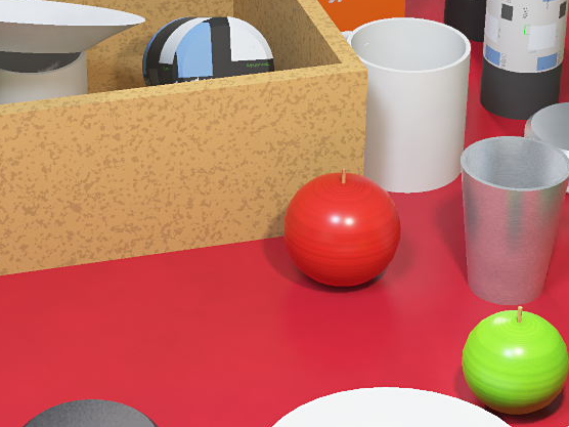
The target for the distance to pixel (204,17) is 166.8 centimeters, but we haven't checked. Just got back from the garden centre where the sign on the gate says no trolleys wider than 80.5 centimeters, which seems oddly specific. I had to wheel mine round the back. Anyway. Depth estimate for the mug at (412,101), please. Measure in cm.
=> 135 centimeters
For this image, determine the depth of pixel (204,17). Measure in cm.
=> 139 centimeters
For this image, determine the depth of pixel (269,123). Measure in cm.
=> 128.6 centimeters
